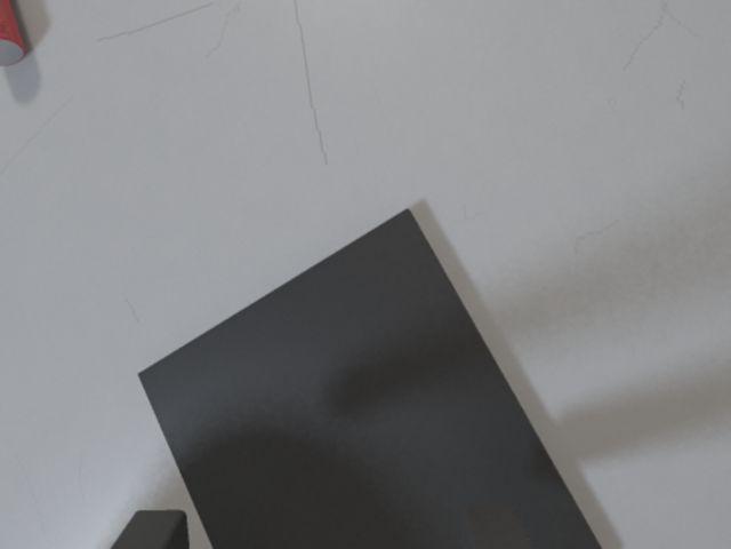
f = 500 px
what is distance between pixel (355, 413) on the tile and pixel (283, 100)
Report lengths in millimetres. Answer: 91 millimeters.
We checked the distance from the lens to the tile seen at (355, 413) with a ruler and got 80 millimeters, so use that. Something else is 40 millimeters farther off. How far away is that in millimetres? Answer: 120 millimeters.
